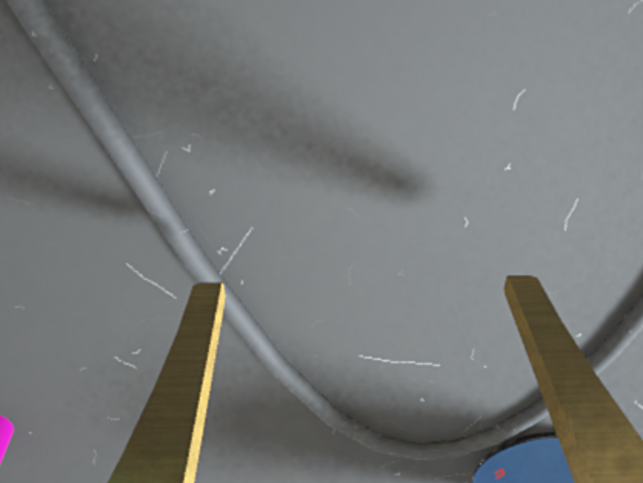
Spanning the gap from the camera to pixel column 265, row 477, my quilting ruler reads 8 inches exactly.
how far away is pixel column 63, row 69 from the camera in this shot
3.8 inches
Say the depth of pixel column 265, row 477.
8 inches
